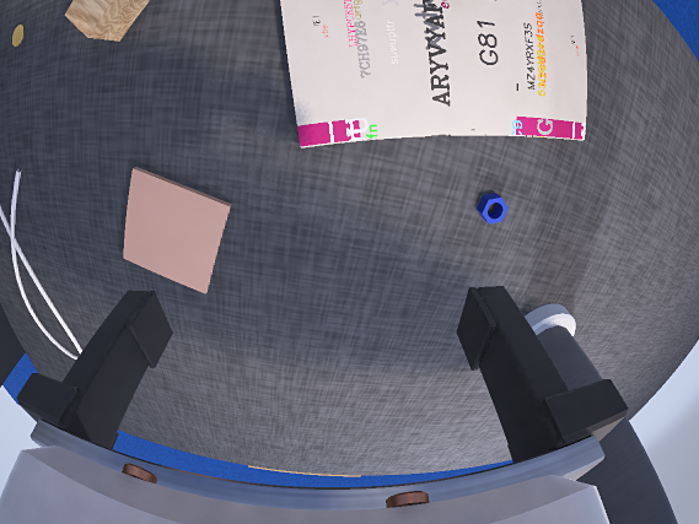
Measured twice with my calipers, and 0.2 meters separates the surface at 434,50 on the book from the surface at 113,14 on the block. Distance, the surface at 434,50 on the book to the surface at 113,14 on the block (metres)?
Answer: 0.2 meters
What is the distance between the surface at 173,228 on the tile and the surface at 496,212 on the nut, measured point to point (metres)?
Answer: 0.241 meters
